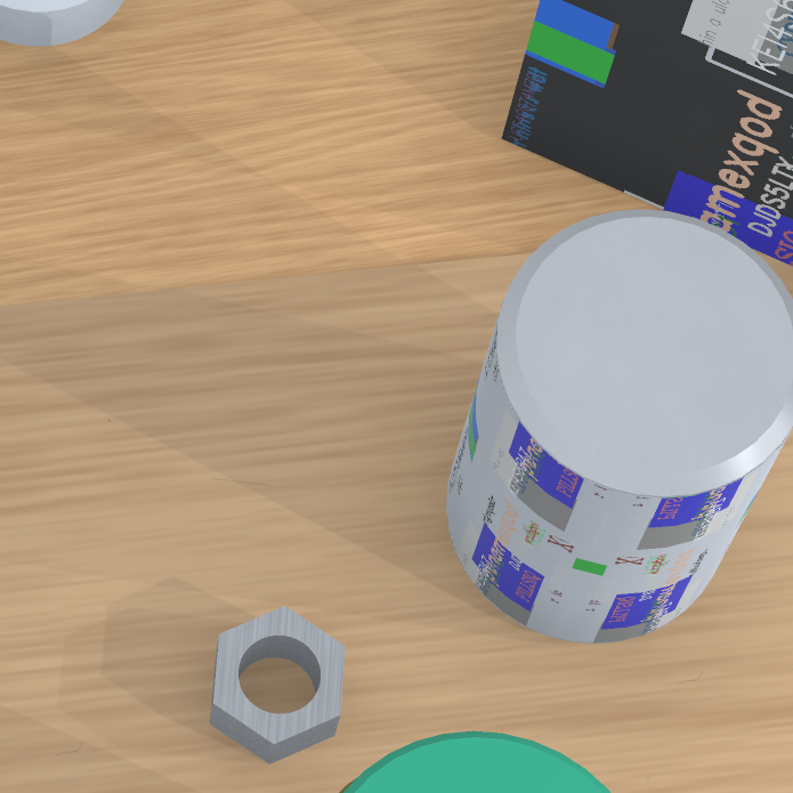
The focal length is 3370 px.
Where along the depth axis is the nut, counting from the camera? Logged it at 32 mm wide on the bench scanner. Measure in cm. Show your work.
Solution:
True span = 3.2 cm (as stated)
Endpoints: (213, 679), (342, 690)
Span in the image = sqrt((342 - 213)^2 + (690 - 679)^2) = 129 px
Depth = focal length * true span / span in the image = 3370 * 3.2 / 129 = 83.6 cm
